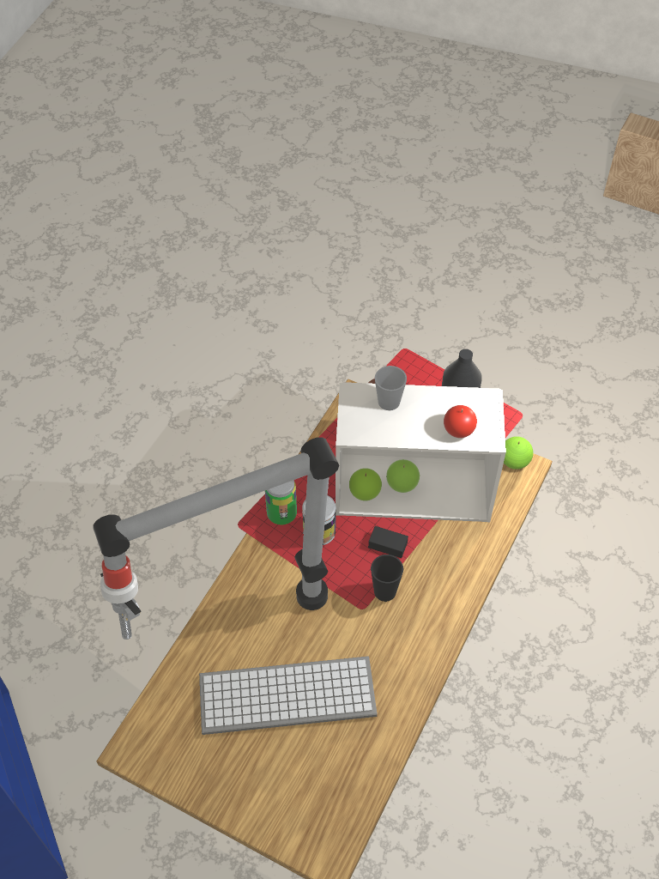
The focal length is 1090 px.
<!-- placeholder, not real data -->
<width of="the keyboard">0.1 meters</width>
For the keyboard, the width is 0.13 meters.
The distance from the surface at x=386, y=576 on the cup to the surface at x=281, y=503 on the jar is 0.28 meters.
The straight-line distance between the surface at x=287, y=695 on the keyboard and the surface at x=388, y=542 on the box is 0.42 meters.
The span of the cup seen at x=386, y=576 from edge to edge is 0.06 meters.
